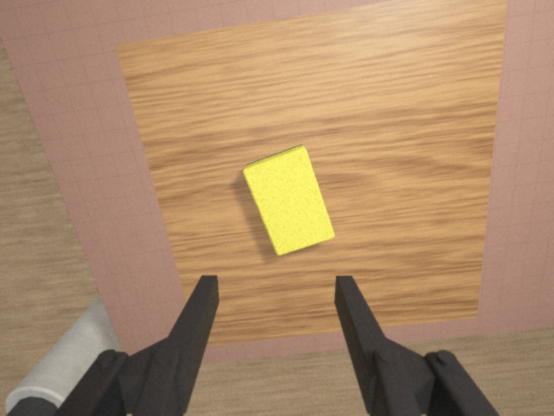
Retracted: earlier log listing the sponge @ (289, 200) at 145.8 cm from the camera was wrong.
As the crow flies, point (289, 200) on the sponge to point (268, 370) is 157.4 cm.
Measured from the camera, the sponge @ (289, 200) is 29.8 cm away.
